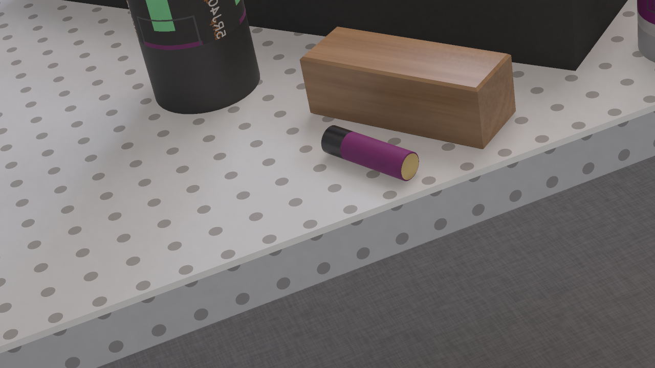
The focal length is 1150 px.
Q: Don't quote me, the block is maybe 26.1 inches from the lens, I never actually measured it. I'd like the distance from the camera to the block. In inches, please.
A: 21.7 inches.
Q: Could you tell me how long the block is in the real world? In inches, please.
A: 4.3 inches.
